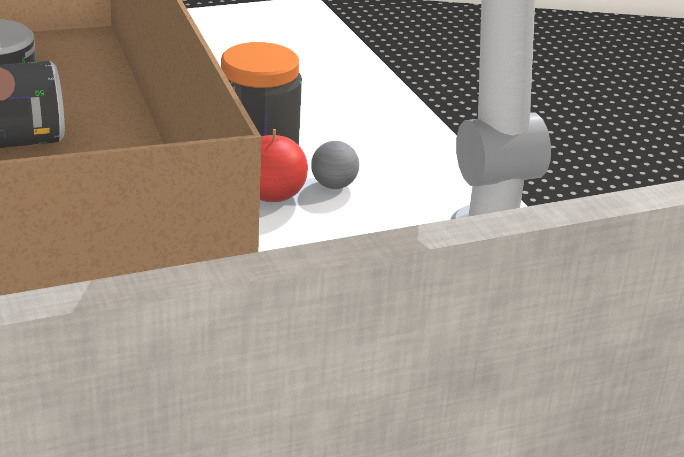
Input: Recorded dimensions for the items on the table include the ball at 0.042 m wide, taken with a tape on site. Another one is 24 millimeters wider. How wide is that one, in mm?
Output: 66
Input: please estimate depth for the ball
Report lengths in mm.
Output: 1110
